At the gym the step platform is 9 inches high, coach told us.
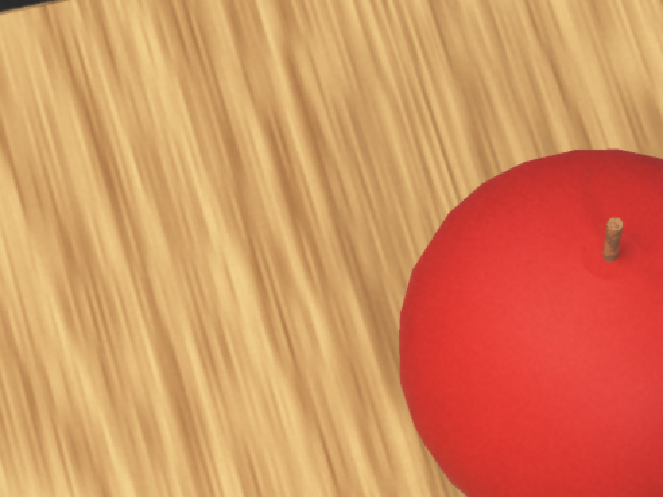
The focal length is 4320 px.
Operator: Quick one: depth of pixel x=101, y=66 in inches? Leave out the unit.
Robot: 31
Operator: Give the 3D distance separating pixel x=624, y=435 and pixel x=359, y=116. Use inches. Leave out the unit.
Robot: 4
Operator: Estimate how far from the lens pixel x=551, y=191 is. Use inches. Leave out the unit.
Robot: 28
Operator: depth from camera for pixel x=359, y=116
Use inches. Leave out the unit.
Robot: 31
